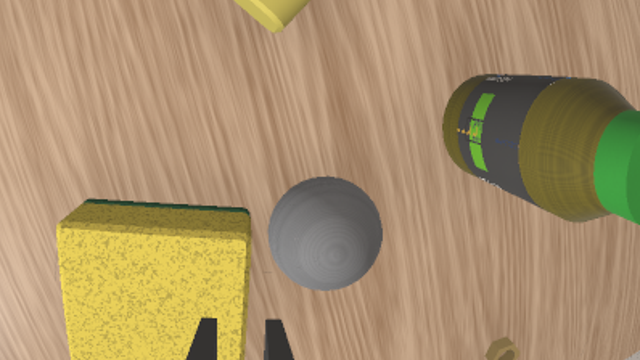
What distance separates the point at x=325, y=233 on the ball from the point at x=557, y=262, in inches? around 5.8 inches
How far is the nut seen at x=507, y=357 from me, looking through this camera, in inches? around 8.8 inches
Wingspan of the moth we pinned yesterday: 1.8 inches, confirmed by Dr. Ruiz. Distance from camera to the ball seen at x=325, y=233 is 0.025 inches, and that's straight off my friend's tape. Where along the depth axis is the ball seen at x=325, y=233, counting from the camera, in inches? 0.025 inches can't be right. It looks like about 5.8 inches.
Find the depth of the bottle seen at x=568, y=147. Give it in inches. around 4.5 inches
